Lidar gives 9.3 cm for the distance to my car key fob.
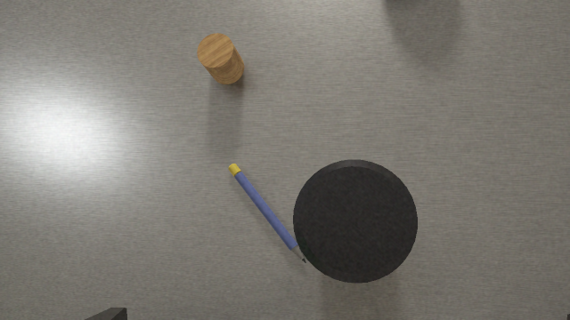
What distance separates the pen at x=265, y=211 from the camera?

30.8 cm

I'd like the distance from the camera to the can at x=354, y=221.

17.2 cm

